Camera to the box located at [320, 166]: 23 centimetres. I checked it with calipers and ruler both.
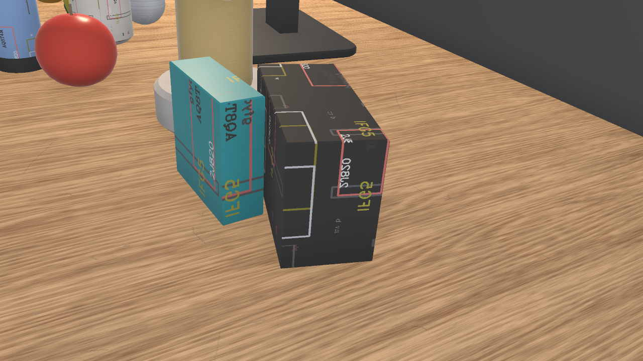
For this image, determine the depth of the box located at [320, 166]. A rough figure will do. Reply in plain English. 23 centimetres, going by the figure you gave.
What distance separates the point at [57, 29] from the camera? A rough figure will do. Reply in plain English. The camera is 39 centimetres from the point at [57, 29].
